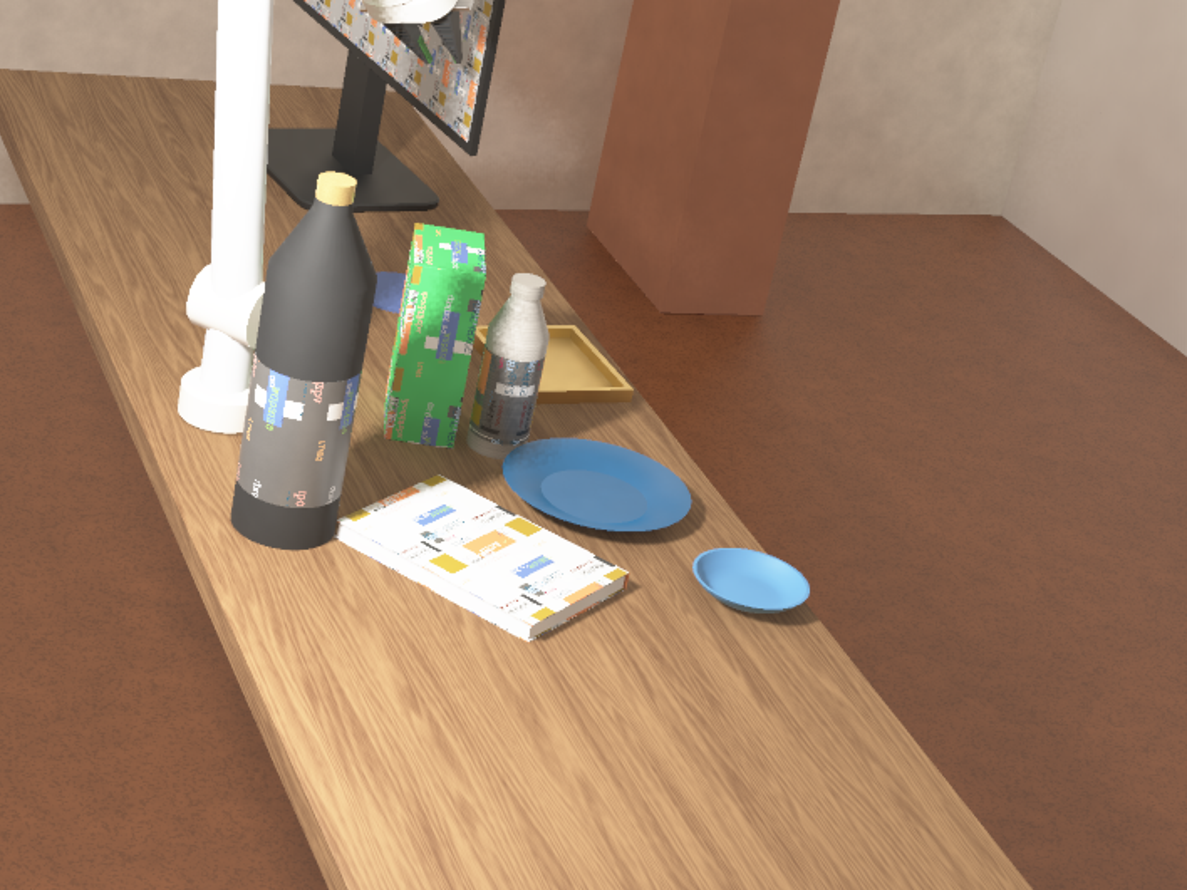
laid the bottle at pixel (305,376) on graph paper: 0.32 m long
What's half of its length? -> That would be 0.16 m.
